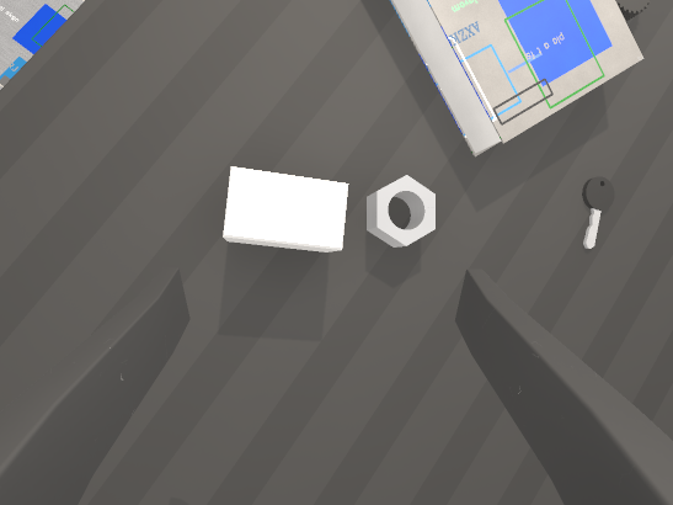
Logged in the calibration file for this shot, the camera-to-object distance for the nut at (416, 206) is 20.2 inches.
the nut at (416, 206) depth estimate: 20.2 inches
